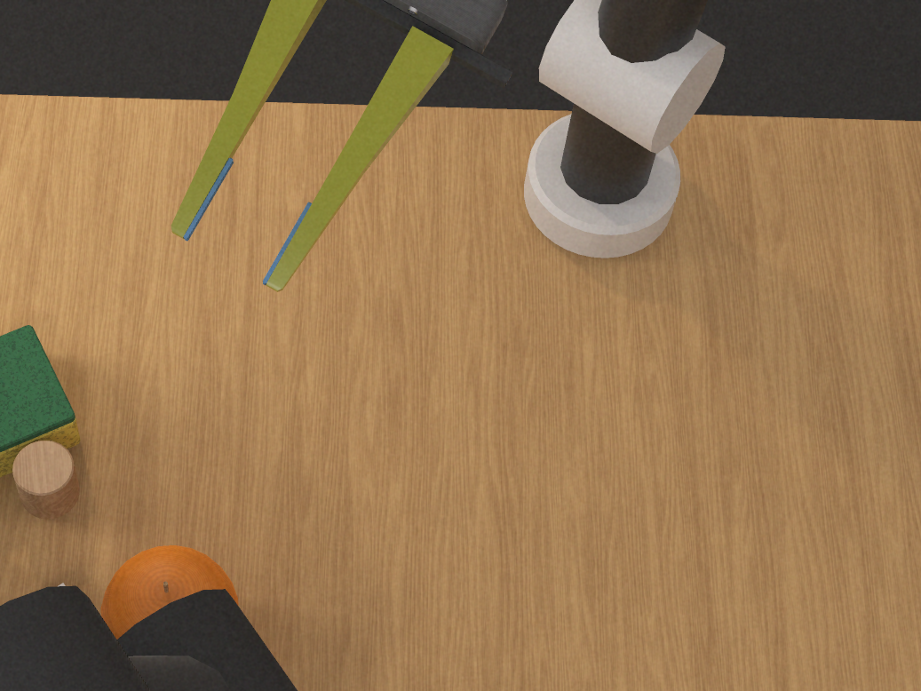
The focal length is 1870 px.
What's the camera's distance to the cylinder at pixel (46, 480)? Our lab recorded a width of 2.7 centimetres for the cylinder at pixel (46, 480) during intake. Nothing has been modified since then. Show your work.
Real span = 2.7 cm (as stated)
Opposite edges: (17, 488), (74, 471)
Apparent span = sqrt((74 - 17)^2 + (488 - 471)^2) = 59 px
Distance from the camera = focal length * real span / apparent span = 1870 * 2.7 / 59 = 85.6 cm
